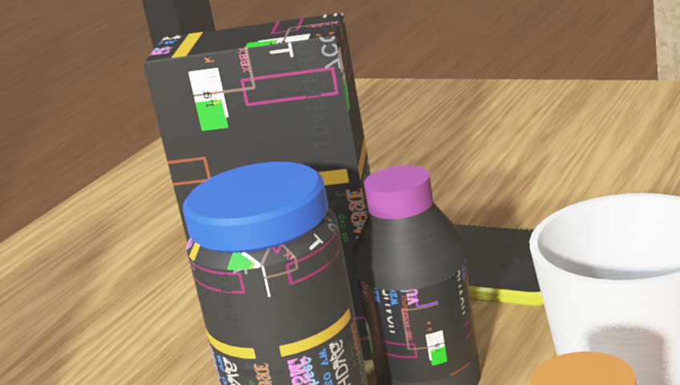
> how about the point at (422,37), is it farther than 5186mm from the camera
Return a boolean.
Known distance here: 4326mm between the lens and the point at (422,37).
false
